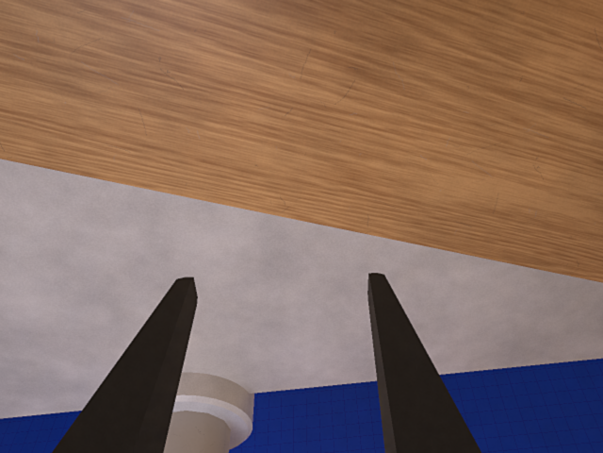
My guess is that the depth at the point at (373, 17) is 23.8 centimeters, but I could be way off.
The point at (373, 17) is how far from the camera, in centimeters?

approx. 20.2 centimeters

